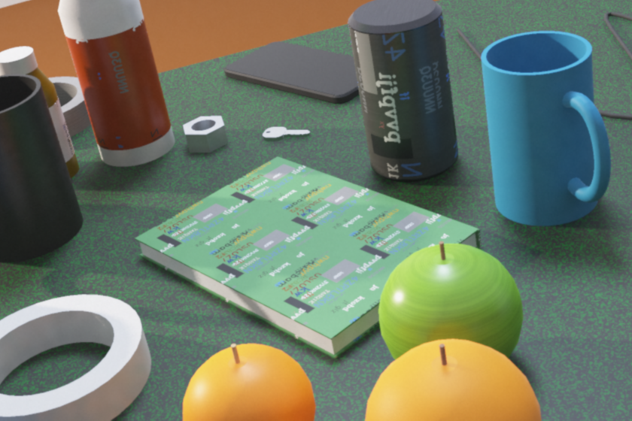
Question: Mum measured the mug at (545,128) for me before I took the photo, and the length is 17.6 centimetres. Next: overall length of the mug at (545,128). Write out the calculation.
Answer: Physical span = 17.6 cm, as given
There's nothing to calculate: the length is 17.6 cm.
